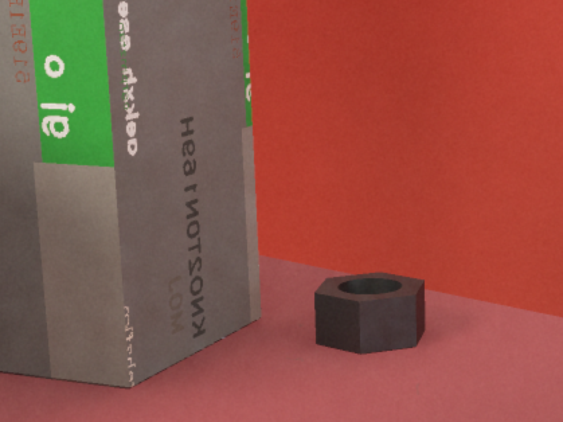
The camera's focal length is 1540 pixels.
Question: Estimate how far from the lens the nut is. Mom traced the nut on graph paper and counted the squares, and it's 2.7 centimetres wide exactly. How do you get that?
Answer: Real size = 2.7 cm (as stated)
Edges: (314, 315), (423, 311)
Apparent size = sqrt((423 - 314)**2 + (315 - 311)**2) = 109 px
Depth = focal length * real size / apparent size = 1540 * 2.7 / 109 = 38.1 cm
